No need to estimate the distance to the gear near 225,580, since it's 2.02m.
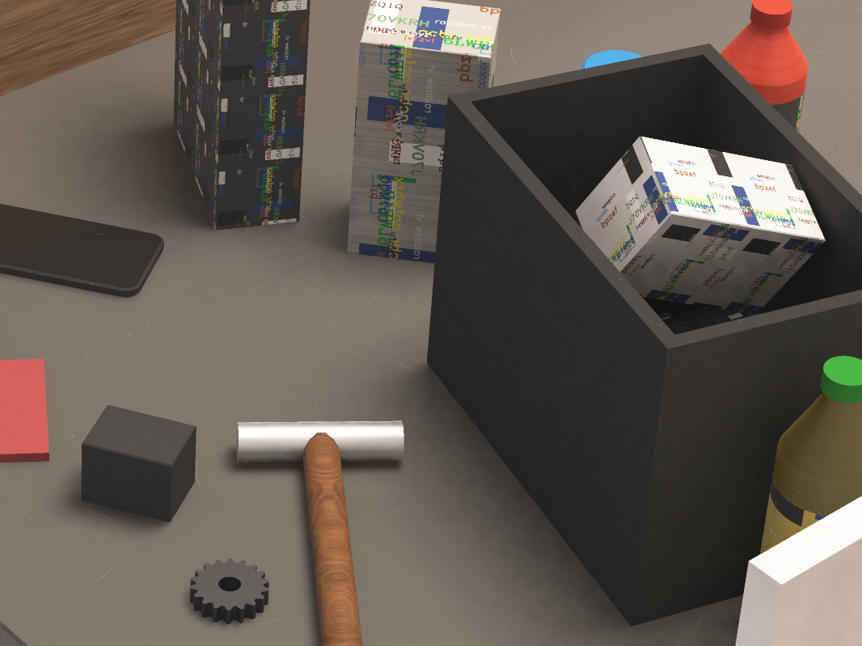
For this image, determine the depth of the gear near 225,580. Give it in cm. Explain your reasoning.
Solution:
Depth = 202.0 cm (as stated)
So the depth is 202.0 cm.
